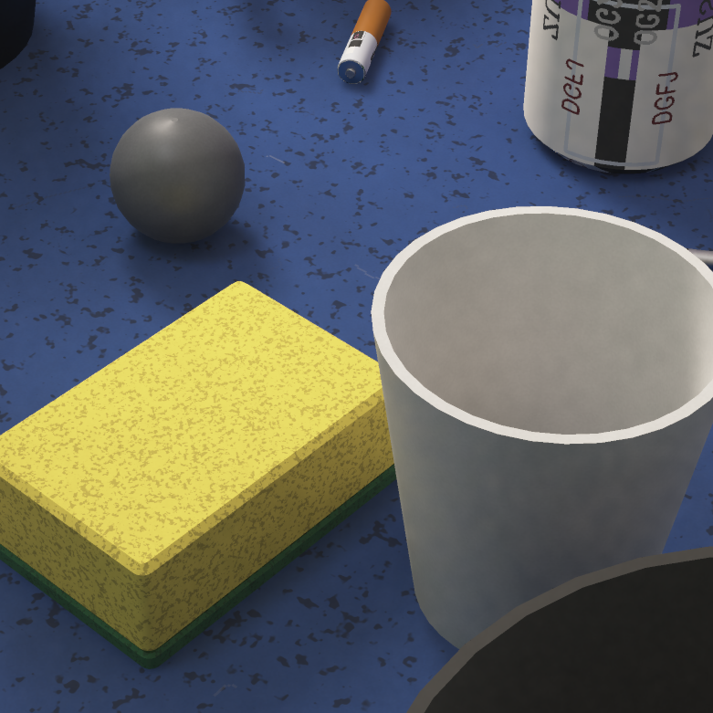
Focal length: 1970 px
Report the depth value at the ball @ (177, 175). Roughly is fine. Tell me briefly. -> 61 centimetres.
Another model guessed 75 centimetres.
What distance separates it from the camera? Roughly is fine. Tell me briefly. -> About 61 centimetres from the camera.
